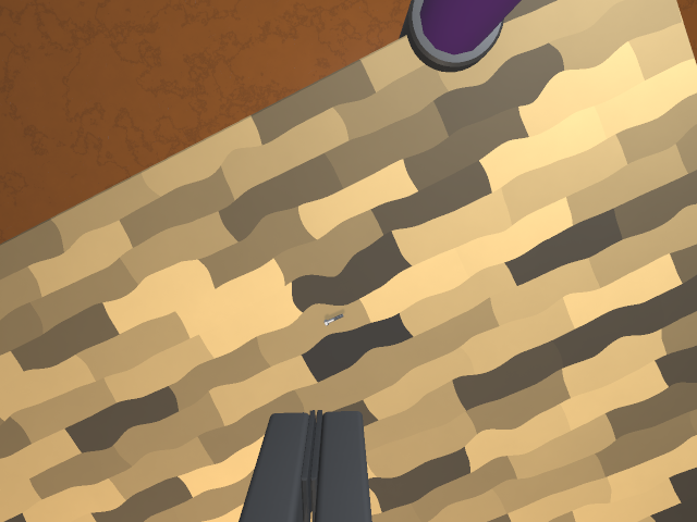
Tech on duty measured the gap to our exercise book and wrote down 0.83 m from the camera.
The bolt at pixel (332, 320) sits 0.43 m from the camera.
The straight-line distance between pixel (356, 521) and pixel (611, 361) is 0.466 m.
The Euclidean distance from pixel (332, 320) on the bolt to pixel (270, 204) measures 0.141 m.
